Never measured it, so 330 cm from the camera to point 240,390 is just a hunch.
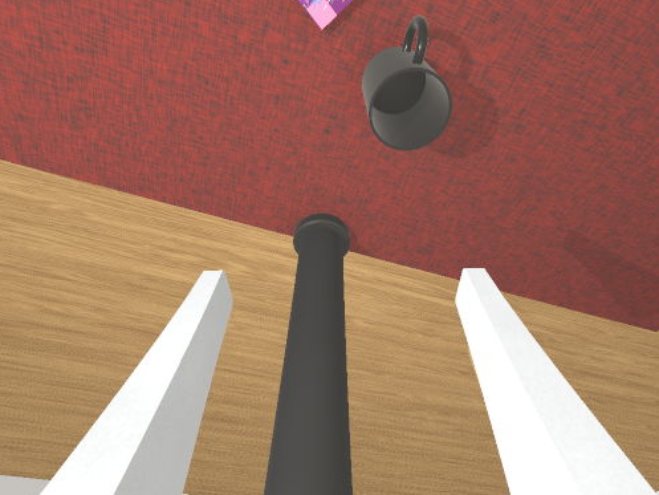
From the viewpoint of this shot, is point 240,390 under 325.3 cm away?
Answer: yes
